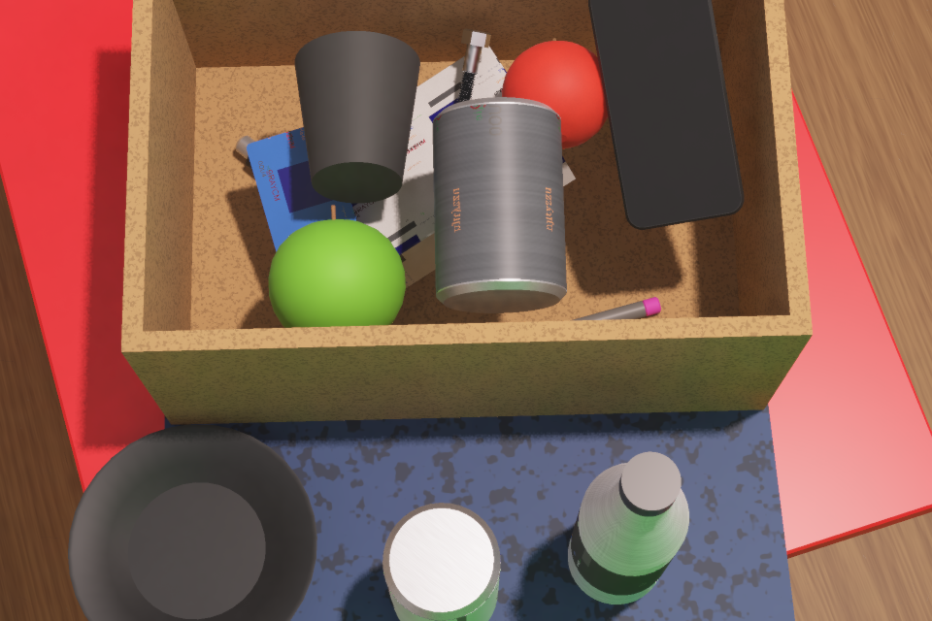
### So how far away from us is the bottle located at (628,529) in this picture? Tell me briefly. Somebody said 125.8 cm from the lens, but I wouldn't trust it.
Around 93.6 cm.

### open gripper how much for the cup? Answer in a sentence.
I'd estimate 6.6 cm.

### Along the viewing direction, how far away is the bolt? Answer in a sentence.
That's 110.4 cm.

